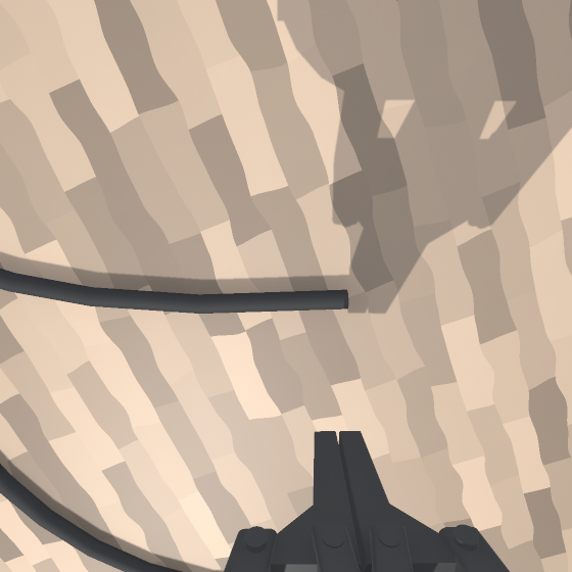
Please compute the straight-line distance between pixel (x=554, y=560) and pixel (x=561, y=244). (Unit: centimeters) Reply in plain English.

Around 14.6 centimetres.

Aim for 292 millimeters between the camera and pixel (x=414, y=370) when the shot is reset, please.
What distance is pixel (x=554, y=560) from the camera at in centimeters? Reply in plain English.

Somewhere near 18 centimetres.

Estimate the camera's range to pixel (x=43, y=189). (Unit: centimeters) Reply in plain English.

Roughly 13.1 centimetres from the viewpoint.

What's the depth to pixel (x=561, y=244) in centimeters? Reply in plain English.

Approximately 13.5 centimetres.

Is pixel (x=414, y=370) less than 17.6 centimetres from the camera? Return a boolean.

true

